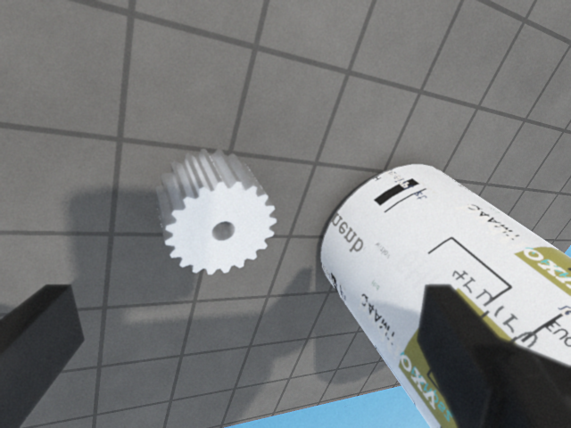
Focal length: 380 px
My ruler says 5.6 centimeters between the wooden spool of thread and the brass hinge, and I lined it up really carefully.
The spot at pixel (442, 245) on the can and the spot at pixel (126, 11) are 11.6 centimeters apart.
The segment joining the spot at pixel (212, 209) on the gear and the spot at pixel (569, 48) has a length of 17.3 centimeters.
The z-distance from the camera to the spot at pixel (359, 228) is 15 centimeters.
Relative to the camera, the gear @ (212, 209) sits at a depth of 11.4 centimeters.
